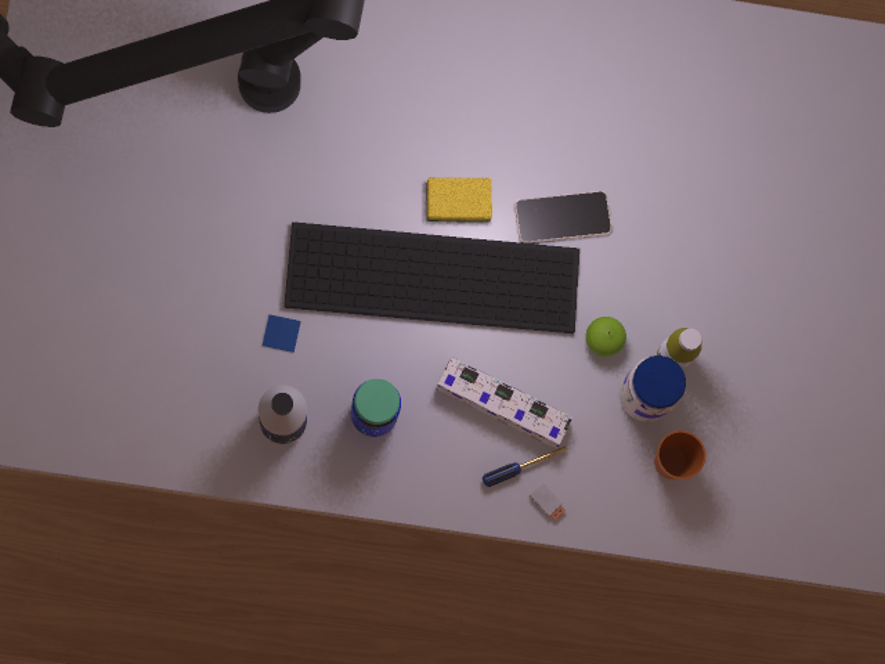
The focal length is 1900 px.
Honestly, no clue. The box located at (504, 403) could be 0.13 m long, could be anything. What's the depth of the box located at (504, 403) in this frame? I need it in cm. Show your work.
Physical span ≈ 19.8 cm
Endpoints: (444, 372), (565, 433)
Span in the image = √((565 − 444)² + (433 − 372)²) = 136 px
Distance from the camera = focal length × physical span / span in the image = 1900 × 19.8 / 136 = 276.6 cm
